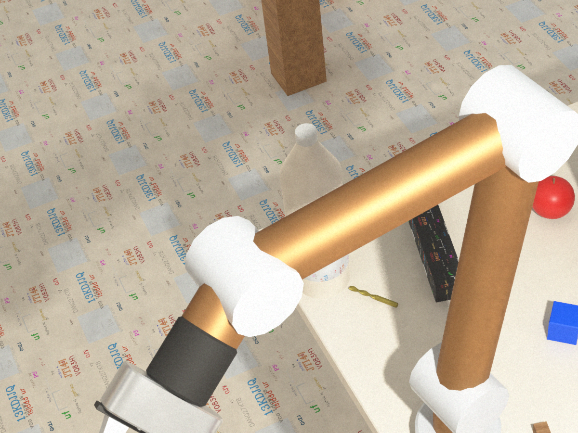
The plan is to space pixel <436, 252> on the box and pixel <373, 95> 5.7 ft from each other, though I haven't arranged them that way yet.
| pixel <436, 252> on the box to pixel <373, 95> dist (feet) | 4.8 |
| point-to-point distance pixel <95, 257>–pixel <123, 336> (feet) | 0.9 |
